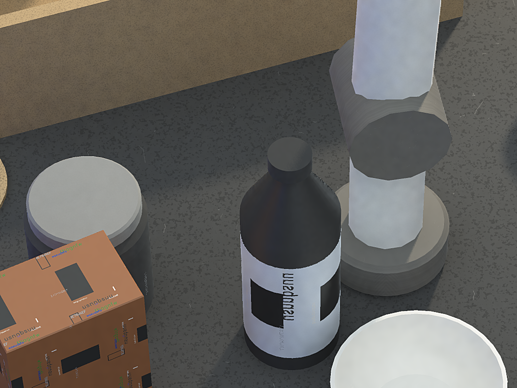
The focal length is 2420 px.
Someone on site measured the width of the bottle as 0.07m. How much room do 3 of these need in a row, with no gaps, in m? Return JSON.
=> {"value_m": 0.21}
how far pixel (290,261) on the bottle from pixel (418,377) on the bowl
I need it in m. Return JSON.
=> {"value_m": 0.16}
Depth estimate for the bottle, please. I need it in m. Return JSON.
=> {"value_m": 1.67}
